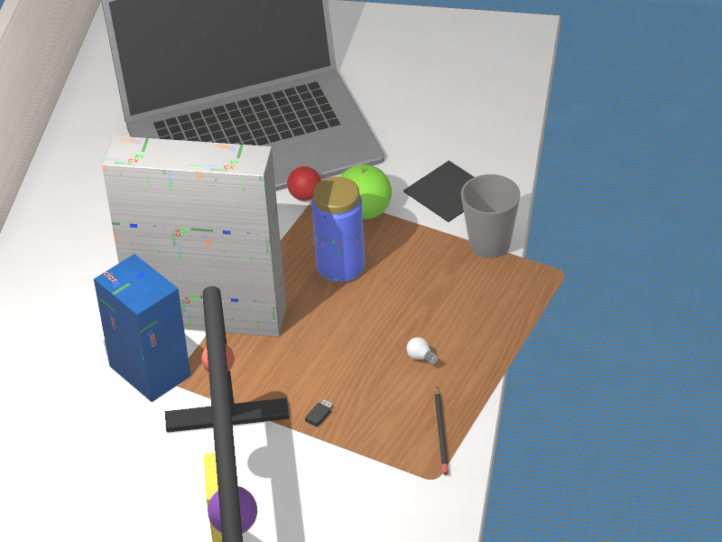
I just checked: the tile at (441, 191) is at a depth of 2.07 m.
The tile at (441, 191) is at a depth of 2.07 m.
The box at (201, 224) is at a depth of 1.84 m.
